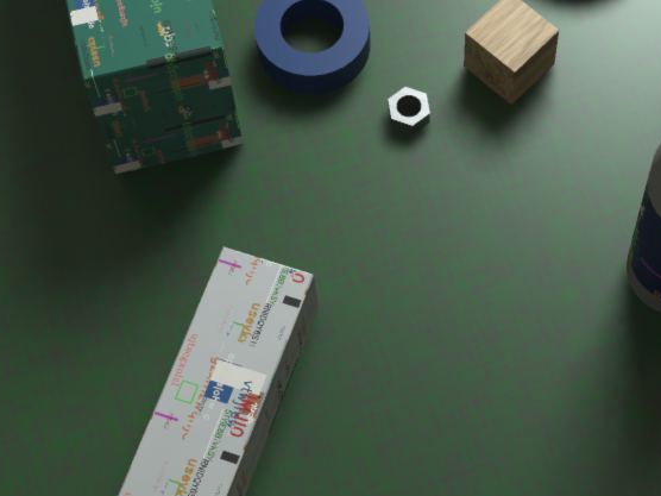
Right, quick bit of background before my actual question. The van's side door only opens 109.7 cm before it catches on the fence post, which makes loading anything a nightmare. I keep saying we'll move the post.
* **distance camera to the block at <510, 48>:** 85.4 cm
